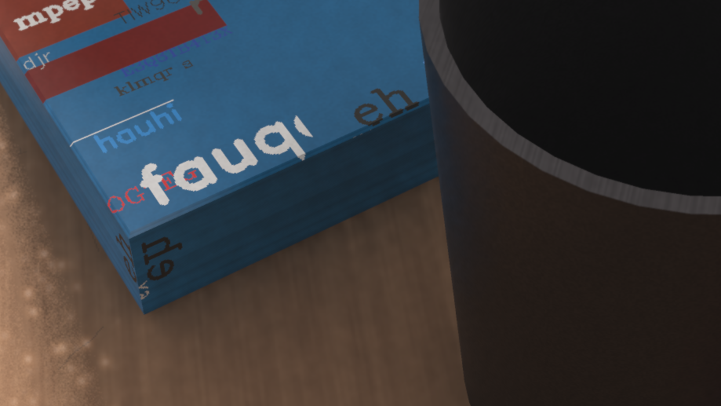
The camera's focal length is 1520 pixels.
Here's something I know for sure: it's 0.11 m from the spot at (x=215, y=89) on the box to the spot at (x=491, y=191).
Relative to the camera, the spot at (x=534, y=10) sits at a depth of 0.27 m.
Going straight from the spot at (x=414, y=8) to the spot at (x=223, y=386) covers 0.09 m.
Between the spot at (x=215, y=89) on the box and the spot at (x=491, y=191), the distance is 0.11 m.
